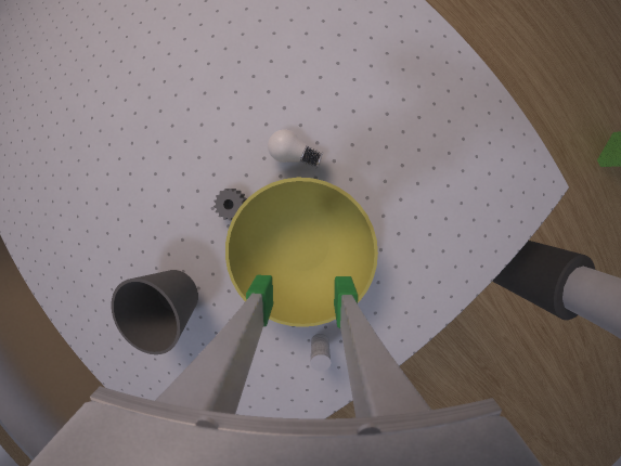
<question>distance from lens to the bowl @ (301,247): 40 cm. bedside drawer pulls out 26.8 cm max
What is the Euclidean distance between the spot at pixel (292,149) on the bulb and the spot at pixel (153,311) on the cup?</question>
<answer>29.7 cm</answer>
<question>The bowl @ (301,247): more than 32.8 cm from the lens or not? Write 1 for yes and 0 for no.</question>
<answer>1</answer>
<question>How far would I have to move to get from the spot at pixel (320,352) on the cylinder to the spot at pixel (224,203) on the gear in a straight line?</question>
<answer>22.5 cm</answer>
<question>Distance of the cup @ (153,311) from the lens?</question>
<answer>39.1 cm</answer>
